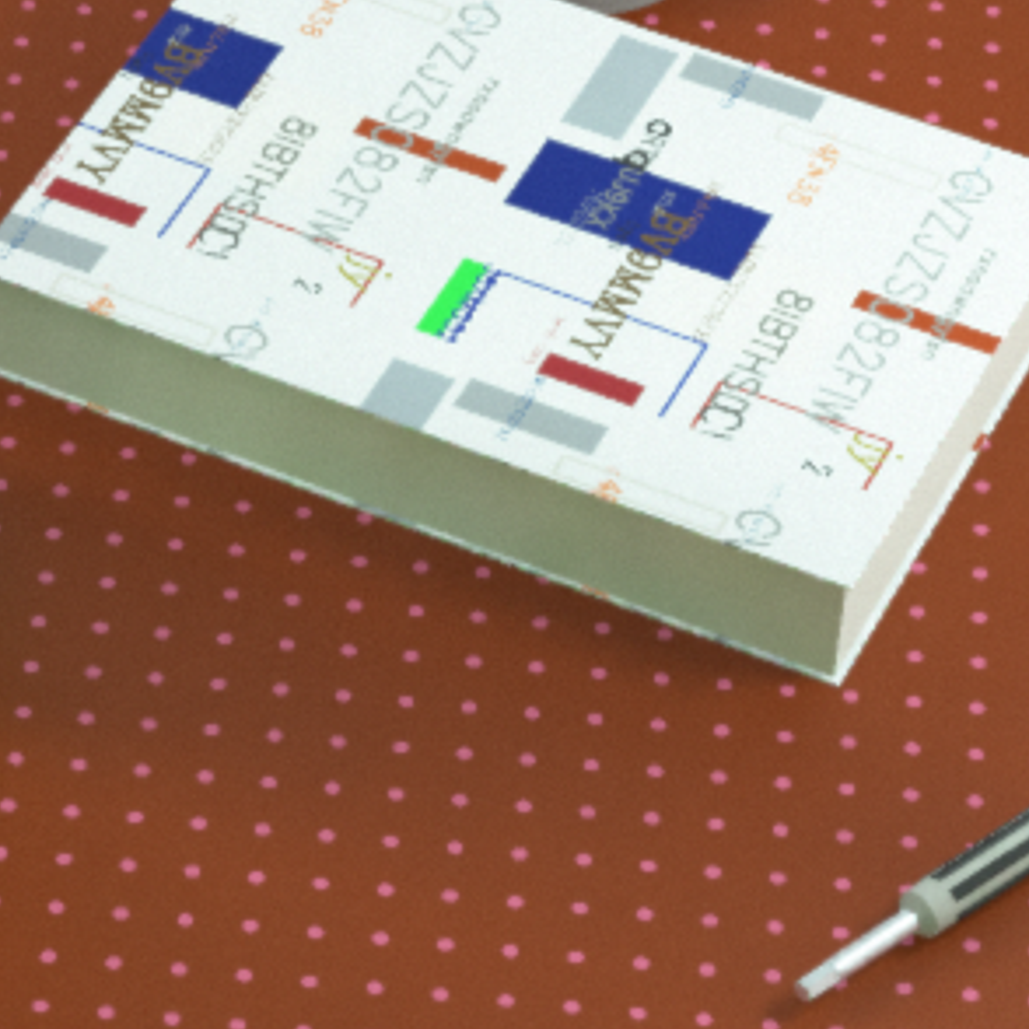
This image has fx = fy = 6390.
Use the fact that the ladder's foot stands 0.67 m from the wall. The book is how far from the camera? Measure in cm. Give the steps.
Real size ≈ 25.1 cm
Opposite edges: (93, 111), (983, 440)
Size in pixels = √((983 - 93)² + (440 - 111)²) = 949 px
Depth = focal length · real size / size in pixels = 6390 · 25.1 / 949 = 169.0 cm
